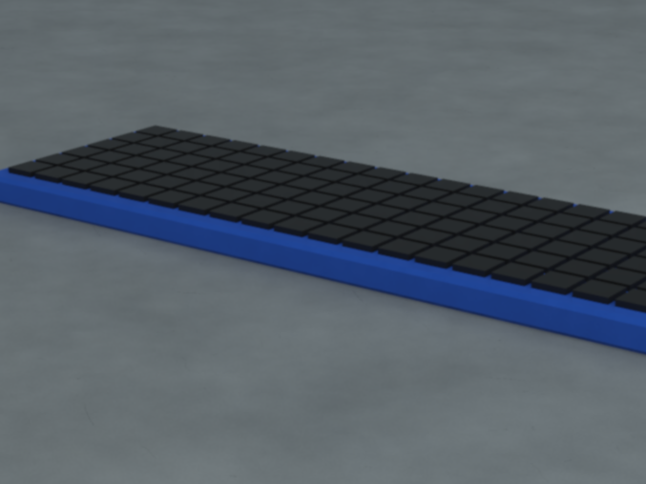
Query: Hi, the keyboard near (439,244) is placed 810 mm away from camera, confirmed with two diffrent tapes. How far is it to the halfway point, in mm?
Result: Going by the figure you gave, it's 405 mm.
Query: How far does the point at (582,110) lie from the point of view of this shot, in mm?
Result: That's 1145 mm.
